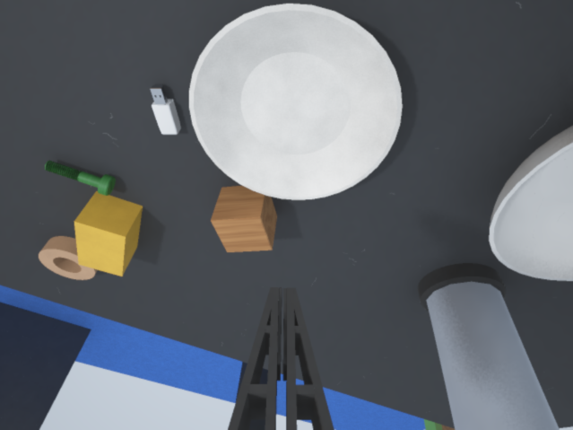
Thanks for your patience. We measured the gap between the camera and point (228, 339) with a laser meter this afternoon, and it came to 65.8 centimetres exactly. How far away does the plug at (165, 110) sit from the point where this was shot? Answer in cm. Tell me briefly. It's 28.1 cm away.
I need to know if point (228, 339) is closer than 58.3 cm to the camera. No
